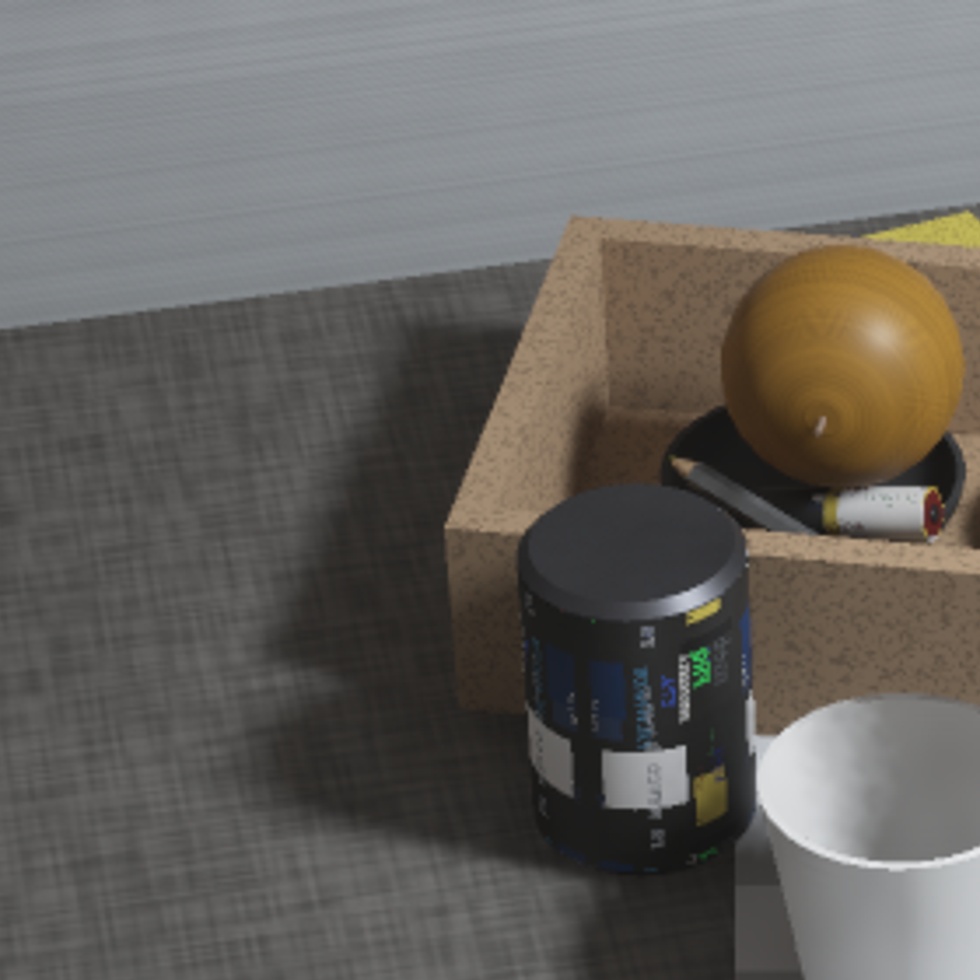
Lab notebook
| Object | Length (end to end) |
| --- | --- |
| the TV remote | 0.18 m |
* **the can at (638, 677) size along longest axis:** 0.13 m.
